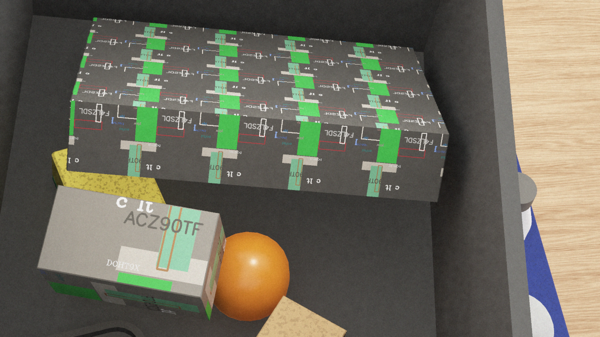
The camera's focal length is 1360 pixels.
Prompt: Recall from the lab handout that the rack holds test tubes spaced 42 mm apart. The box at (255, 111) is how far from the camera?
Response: Approximately 1053 mm.

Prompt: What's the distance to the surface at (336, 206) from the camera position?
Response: Approximately 1201 mm.

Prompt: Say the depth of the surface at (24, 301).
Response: Approximately 1110 mm.

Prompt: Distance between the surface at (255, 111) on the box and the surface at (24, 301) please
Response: Approximately 251 mm.

